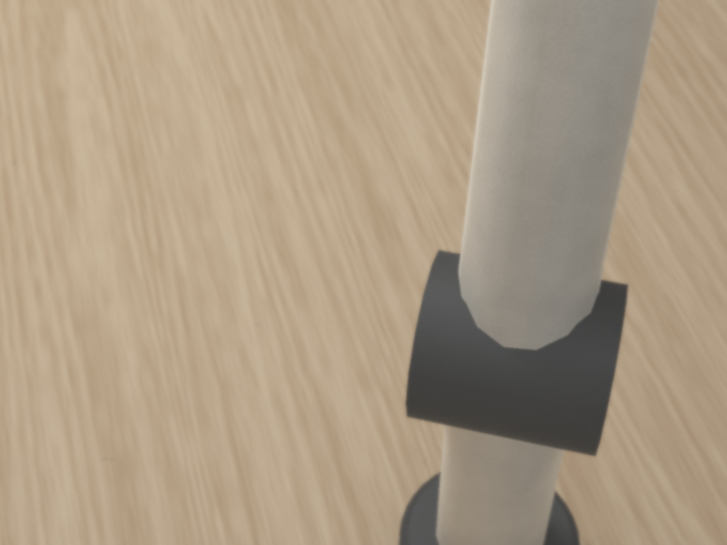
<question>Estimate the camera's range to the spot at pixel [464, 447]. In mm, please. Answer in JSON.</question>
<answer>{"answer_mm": 421}</answer>
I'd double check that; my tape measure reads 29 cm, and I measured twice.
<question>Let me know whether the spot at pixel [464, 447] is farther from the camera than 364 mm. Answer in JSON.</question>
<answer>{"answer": false}</answer>
